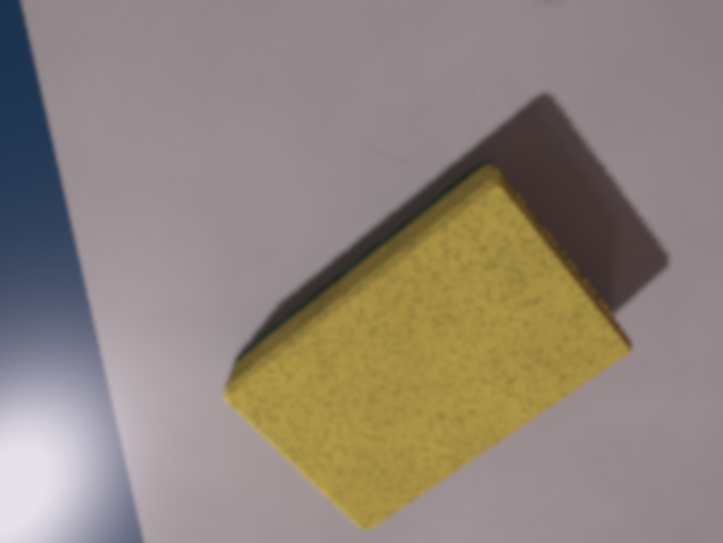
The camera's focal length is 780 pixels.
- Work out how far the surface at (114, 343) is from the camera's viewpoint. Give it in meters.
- 0.267m
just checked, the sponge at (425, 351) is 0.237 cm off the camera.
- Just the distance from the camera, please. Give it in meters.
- It looks closer to 0.237m, so I'd double-check that 0.237 cm.
